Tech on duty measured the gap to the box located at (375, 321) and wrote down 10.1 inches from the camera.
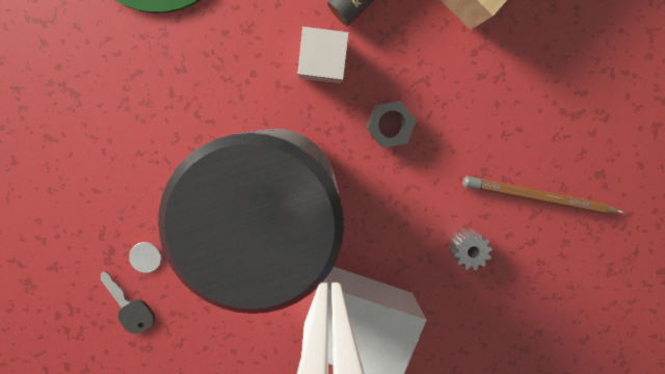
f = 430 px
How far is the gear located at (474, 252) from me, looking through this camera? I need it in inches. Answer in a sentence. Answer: It's 11.3 inches away.
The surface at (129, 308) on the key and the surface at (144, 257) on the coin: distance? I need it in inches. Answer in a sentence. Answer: I get 1.5 inches.
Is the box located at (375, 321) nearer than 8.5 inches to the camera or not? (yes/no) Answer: No
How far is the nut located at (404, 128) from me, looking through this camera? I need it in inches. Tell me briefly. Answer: 10.7 inches.
